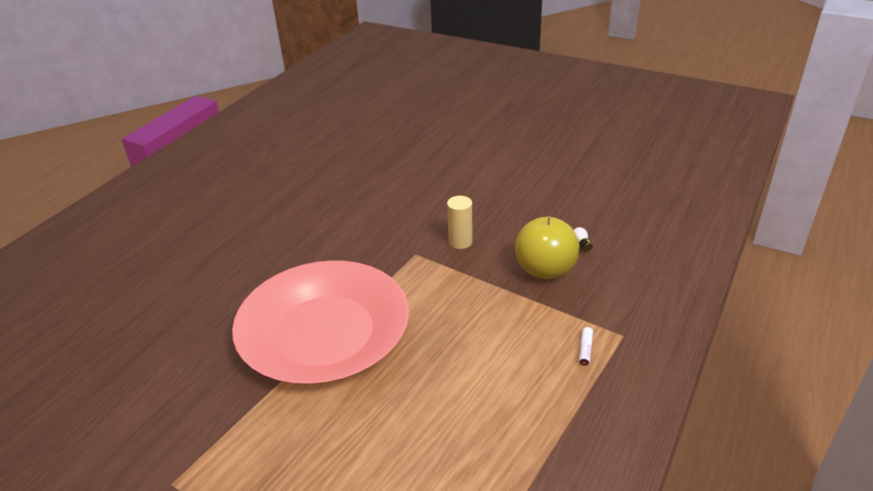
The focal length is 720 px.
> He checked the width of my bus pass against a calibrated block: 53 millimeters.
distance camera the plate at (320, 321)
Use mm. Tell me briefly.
757 millimeters.
